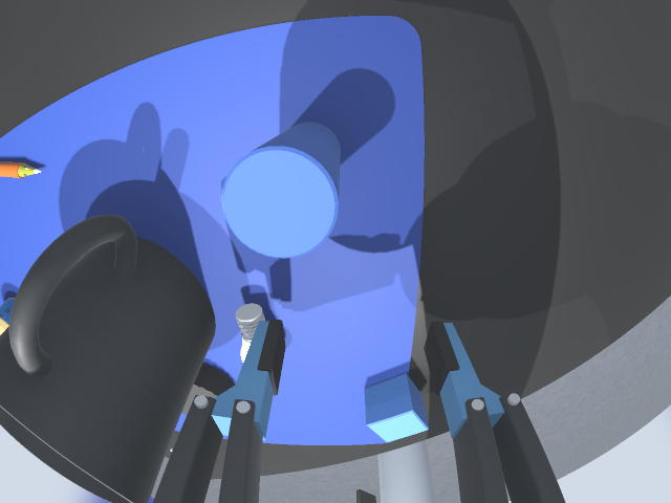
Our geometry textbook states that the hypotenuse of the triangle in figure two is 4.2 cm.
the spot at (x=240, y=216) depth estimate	6.1 cm
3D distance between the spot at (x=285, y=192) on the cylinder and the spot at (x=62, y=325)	9.7 cm
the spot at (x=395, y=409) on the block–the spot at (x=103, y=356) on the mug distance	14.8 cm
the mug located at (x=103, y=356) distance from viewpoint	8 cm
